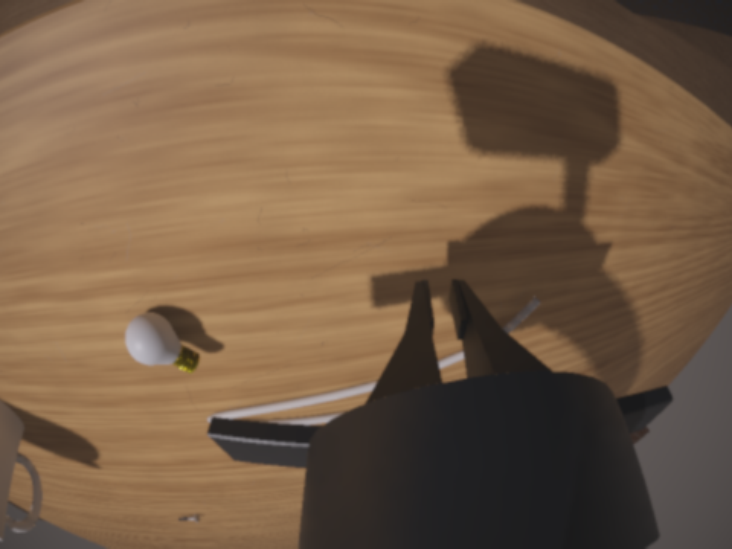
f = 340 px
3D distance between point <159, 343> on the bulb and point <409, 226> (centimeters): 12.5
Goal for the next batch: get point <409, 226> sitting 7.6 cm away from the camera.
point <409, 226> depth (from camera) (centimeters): 15.2
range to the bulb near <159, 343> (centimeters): 13
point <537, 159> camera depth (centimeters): 14.6
